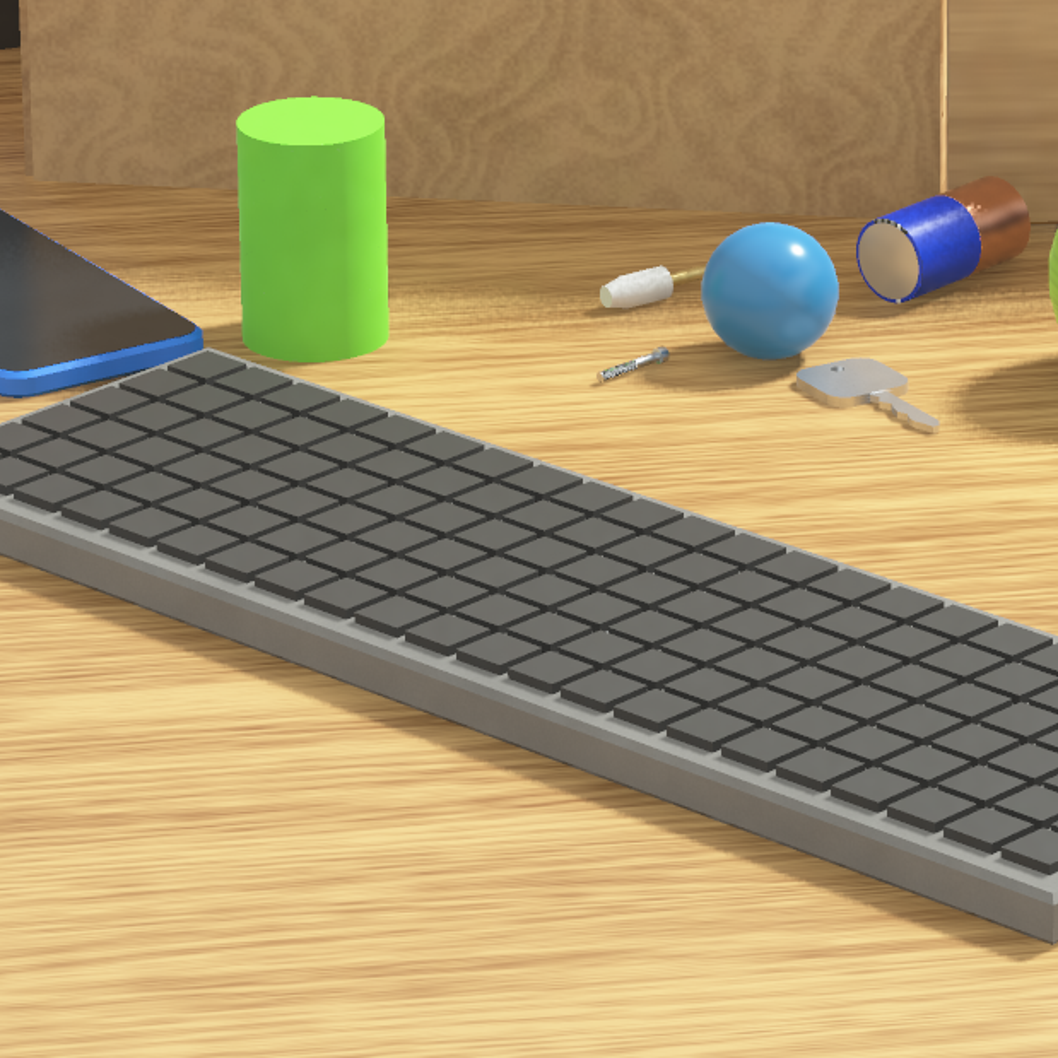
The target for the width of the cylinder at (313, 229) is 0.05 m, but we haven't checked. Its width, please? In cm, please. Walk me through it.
Distance from the camera ≈ 255.6 cm
Edge pixels: (239, 231), (384, 227)
Apparent size = sqrt((384 - 239)^2 + (231 - 227)^2) = 145 px
Focal length ≈ 8800 px
Physical size = distance from the camera * apparent size / focal length = 255.6 * 145 / 8800 = 4.2 cm
